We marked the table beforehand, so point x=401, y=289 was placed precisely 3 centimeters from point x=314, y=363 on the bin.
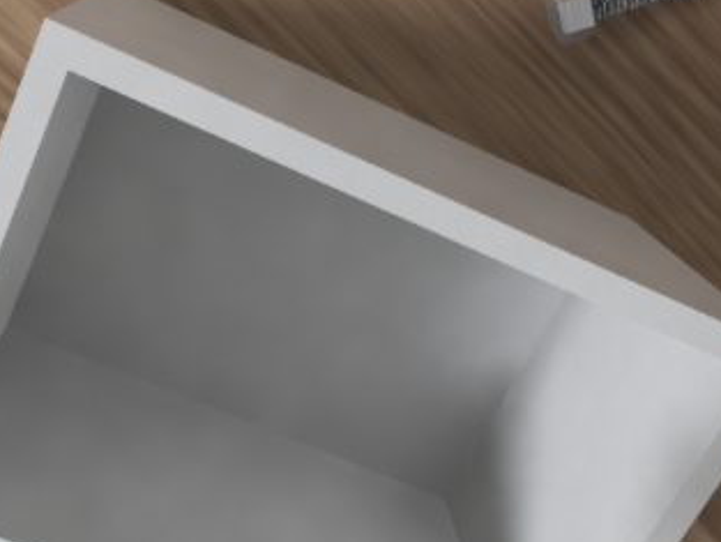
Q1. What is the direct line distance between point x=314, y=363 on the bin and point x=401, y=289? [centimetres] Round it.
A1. 3 centimeters

